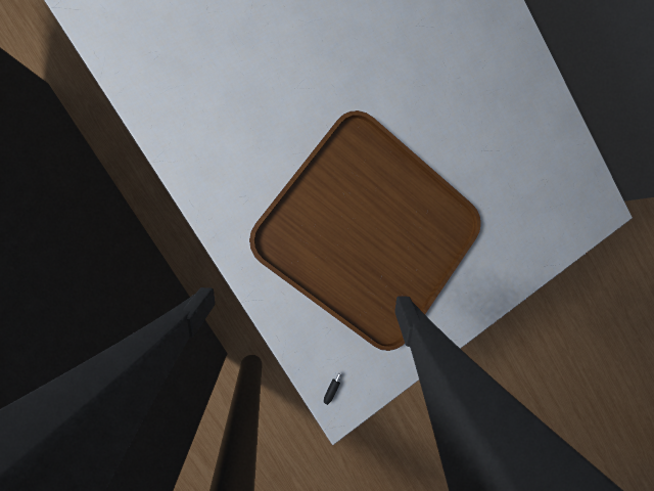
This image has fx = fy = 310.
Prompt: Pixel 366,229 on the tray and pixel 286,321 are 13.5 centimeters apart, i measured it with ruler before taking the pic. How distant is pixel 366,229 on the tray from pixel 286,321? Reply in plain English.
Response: In the real scene, pixel 366,229 on the tray and pixel 286,321 are separated by 13.5 centimeters, point to point.

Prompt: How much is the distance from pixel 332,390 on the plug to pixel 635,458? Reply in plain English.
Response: A straight line from pixel 332,390 on the plug to pixel 635,458 would be 189.6 centimeters long.

